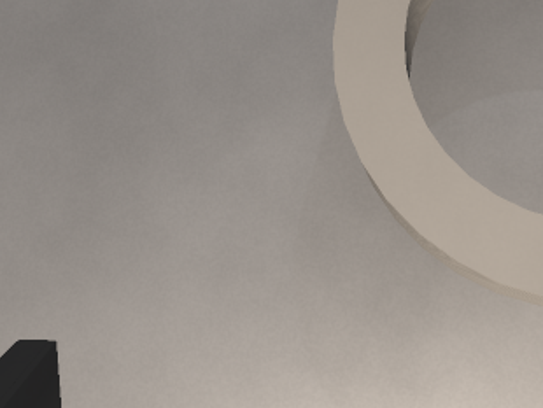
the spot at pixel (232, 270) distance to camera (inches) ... 7.4
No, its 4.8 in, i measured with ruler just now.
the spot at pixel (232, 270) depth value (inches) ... 4.8
